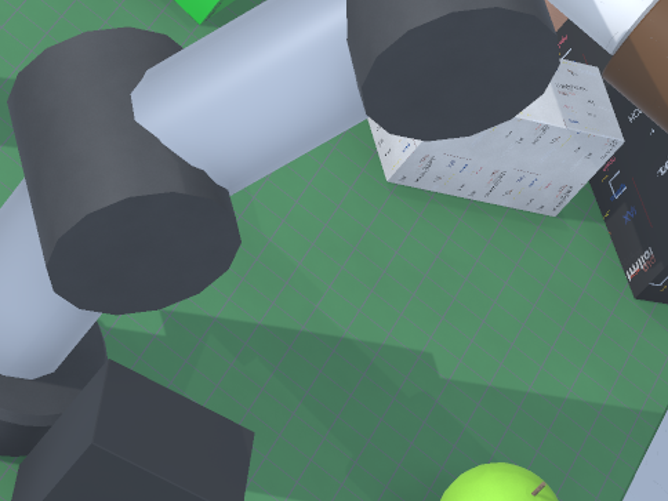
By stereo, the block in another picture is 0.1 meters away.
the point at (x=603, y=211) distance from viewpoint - 2.32 meters
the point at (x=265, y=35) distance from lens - 1.78 meters
